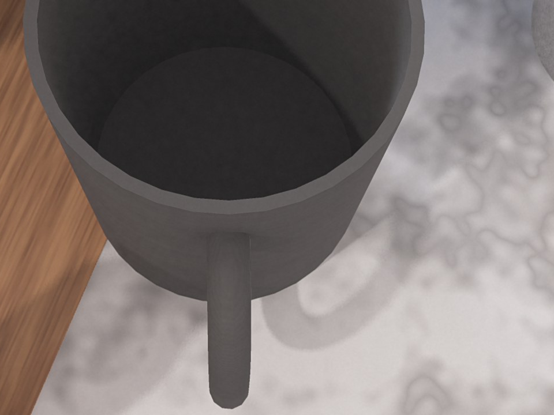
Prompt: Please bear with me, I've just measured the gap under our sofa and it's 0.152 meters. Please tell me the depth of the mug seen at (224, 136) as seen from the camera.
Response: Around 0.324 meters.

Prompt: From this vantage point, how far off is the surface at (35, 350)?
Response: Around 0.307 meters.

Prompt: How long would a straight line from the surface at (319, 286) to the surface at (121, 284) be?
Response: Around 0.063 meters.

